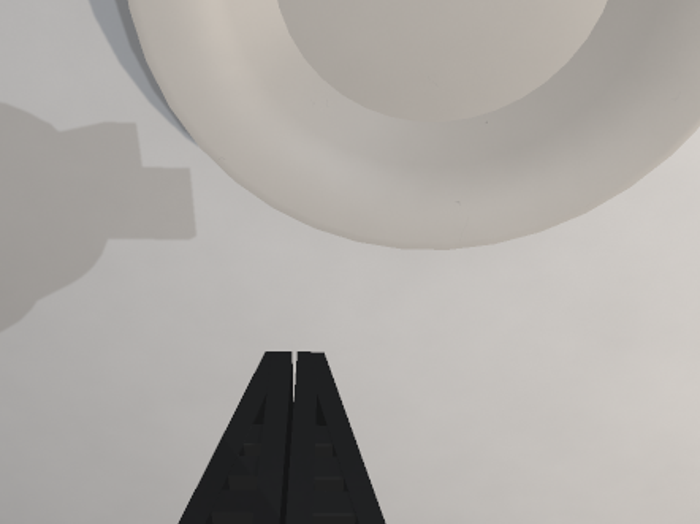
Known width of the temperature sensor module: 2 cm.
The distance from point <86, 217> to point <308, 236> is 8.1 cm.
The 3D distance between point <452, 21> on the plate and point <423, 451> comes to 20.5 cm.
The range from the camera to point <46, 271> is 28.2 cm.
